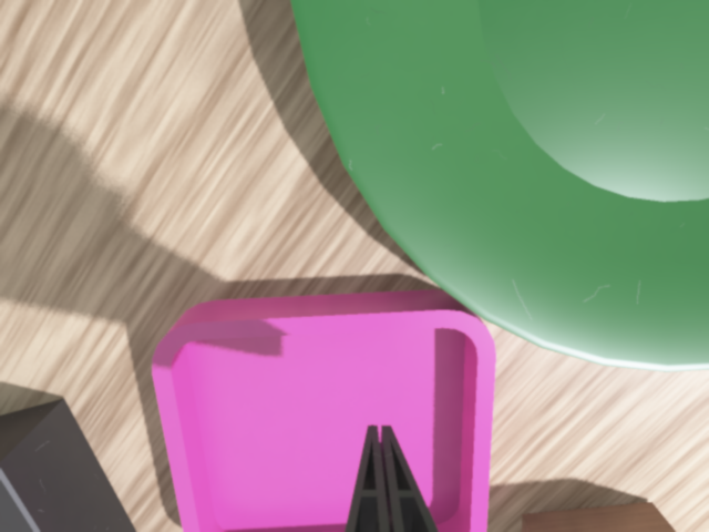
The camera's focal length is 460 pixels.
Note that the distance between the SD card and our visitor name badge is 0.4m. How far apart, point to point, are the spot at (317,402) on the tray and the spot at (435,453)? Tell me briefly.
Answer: Roughly 0.05m.
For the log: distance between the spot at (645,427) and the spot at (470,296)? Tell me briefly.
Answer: Looks like 0.11m.
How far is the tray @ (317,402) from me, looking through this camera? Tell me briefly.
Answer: 0.18m from the camera.
